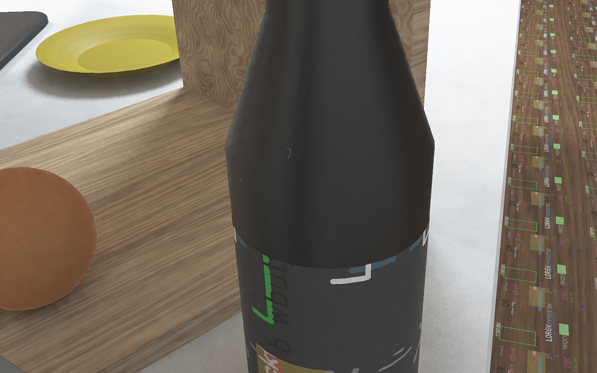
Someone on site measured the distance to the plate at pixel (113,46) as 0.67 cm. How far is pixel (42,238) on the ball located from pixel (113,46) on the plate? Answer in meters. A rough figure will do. ~0.41 meters
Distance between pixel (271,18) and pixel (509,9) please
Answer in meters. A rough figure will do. ~0.63 meters
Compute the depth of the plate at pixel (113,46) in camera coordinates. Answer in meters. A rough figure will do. About 0.67 meters, going by the photo. Is 0.67 cm a typo?
